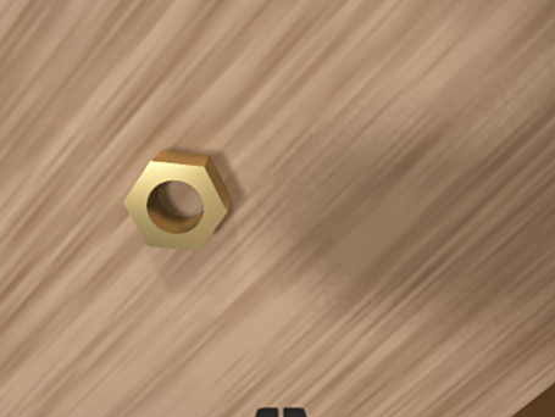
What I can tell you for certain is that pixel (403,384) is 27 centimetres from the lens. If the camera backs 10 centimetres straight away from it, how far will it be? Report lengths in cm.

37

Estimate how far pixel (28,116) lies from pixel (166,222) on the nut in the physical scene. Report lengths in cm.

7.6

